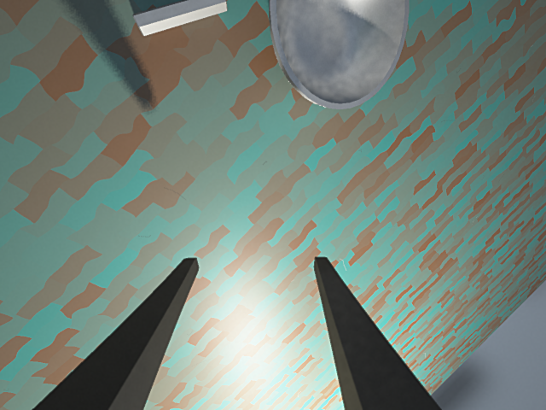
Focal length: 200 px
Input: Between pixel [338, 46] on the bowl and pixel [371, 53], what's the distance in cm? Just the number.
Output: 2.2
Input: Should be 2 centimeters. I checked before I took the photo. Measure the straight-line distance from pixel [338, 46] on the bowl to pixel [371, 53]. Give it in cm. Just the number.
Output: 2
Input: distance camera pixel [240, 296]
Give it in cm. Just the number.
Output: 16.3
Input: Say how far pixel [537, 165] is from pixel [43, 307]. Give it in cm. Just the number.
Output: 49.9
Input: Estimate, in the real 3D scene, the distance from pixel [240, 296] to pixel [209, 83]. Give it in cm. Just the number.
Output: 15.1
